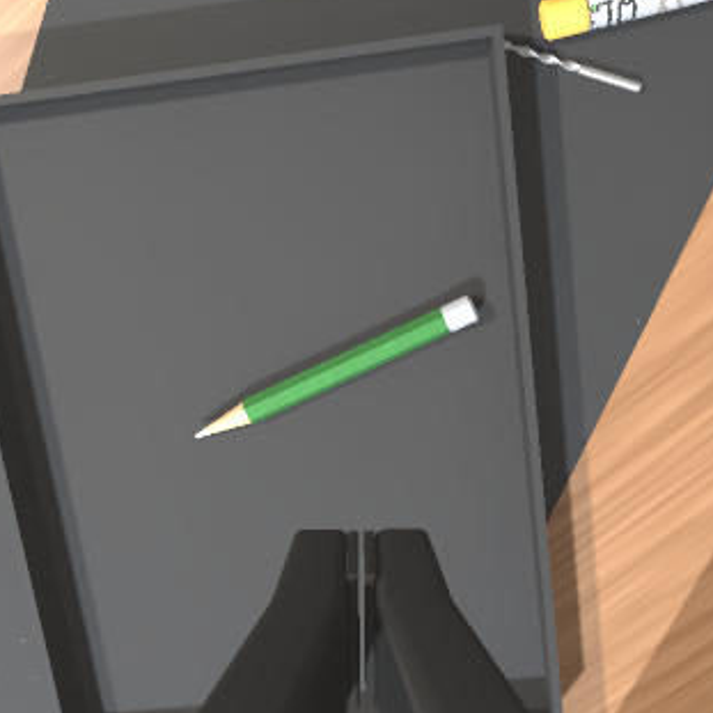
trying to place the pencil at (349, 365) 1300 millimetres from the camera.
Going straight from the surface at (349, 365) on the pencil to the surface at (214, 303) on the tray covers 56 millimetres.
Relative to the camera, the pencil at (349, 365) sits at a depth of 324 millimetres.
